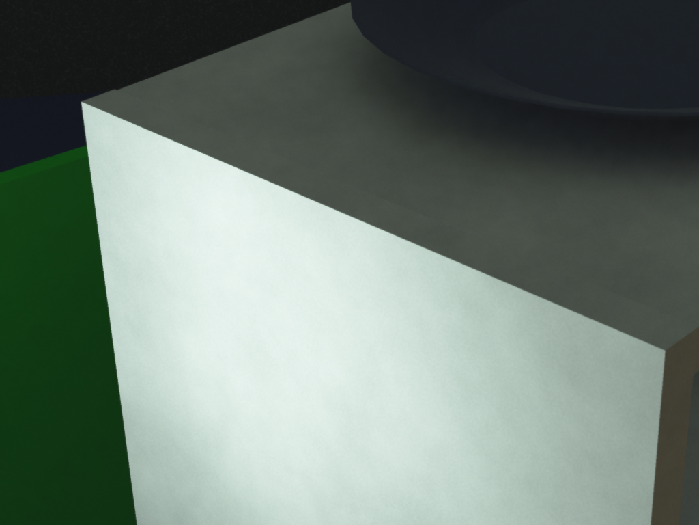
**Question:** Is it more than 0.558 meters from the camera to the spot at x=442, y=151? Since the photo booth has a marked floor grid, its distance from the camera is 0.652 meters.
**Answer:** Yes.

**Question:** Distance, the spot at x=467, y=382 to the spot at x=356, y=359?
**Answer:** 0.064 meters.

